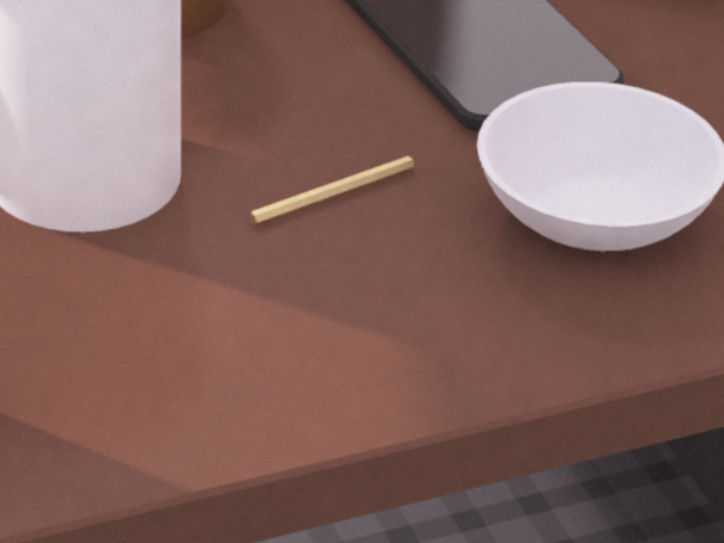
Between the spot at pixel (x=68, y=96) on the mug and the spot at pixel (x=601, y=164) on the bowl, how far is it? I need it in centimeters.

approx. 21.4cm

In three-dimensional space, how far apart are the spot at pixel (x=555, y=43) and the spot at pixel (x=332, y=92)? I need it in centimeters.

approx. 9.6cm

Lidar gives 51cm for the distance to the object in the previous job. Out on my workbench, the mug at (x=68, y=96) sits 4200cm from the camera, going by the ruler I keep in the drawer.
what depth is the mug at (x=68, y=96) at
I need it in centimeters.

That 4200cm doesn't fit this picture. I'd estimate 95.2cm.

